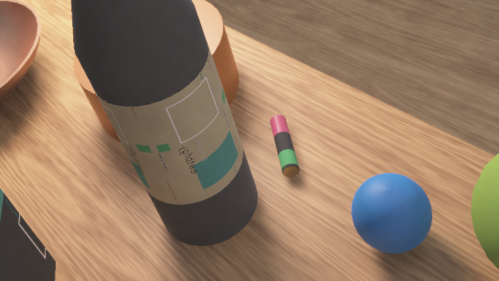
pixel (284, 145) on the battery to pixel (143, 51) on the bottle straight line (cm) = 14.8
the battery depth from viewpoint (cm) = 38.5
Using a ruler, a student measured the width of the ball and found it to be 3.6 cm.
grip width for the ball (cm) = 3.6
